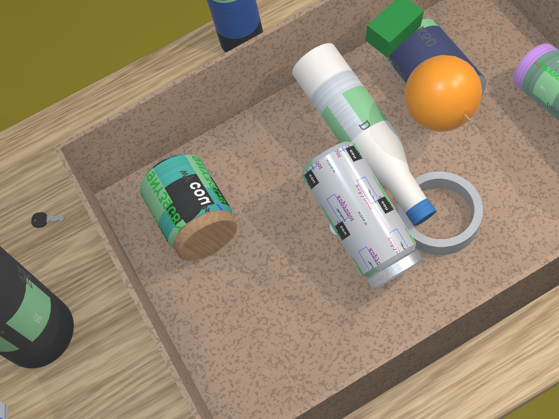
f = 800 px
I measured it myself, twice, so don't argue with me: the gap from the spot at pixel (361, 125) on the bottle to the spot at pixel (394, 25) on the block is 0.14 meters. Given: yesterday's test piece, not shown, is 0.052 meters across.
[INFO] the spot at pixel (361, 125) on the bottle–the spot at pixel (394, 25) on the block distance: 0.14 meters.
